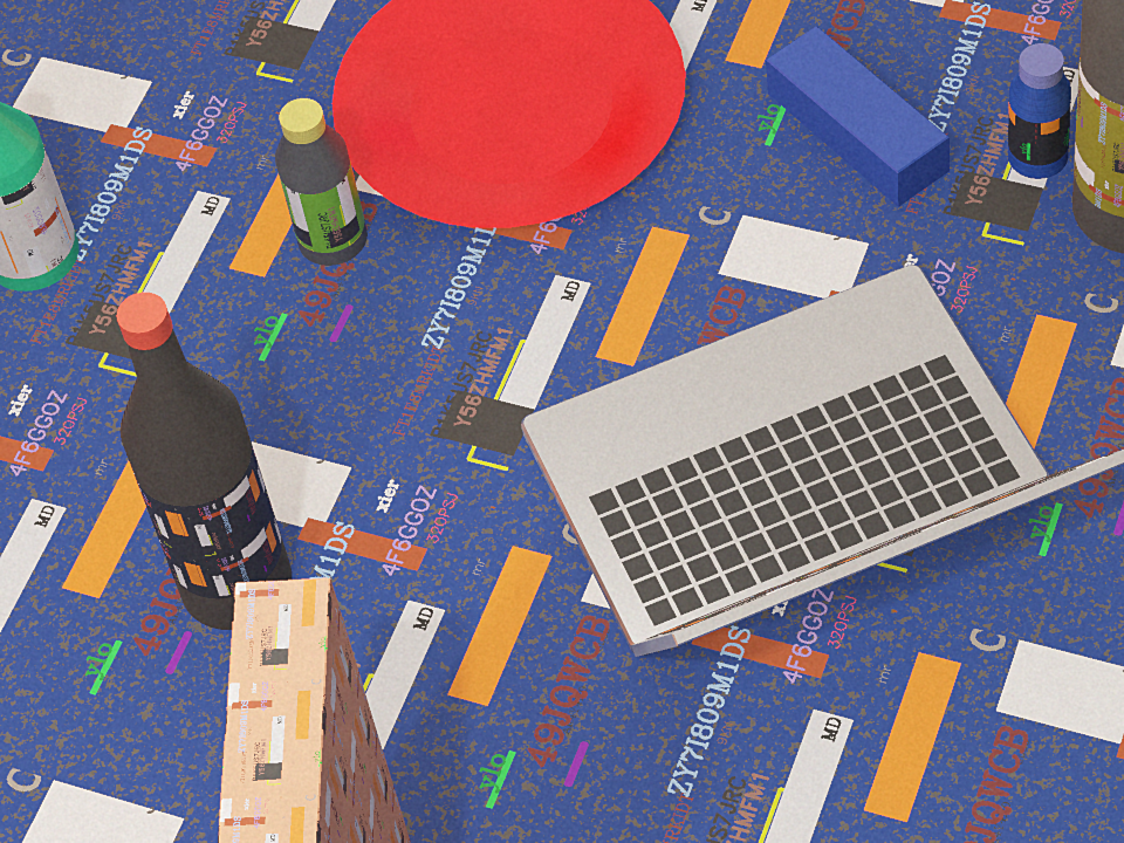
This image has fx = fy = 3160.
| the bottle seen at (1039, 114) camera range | 2.18 m |
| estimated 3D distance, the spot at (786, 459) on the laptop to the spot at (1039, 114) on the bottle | 0.31 m |
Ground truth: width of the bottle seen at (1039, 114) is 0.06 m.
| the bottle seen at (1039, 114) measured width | 0.06 m |
